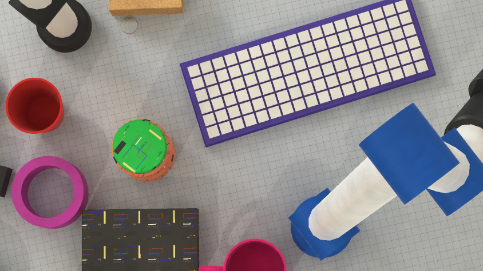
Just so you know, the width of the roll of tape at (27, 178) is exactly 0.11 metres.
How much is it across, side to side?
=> 0.11 metres.
